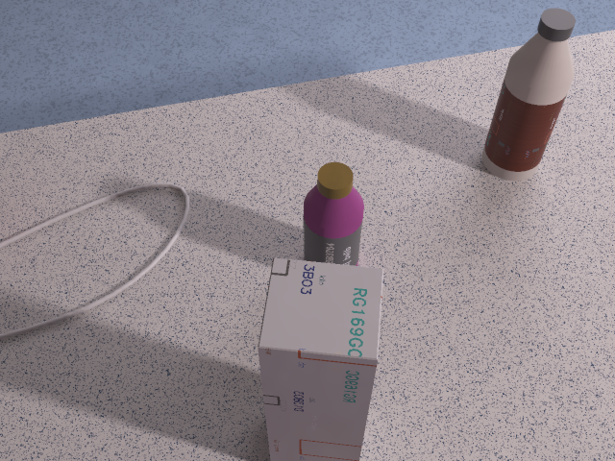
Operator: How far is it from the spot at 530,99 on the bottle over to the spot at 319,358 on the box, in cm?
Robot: I get 38.5 cm.
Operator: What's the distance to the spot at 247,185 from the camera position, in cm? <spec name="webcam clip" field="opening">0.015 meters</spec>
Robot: 78 cm, roughly.
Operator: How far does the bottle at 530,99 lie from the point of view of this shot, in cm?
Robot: Close to 69.2 cm.
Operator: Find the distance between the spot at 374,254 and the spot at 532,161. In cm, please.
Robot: About 19.6 cm, straight-line.
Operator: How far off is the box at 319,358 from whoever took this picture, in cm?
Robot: About 43.2 cm from the camera.
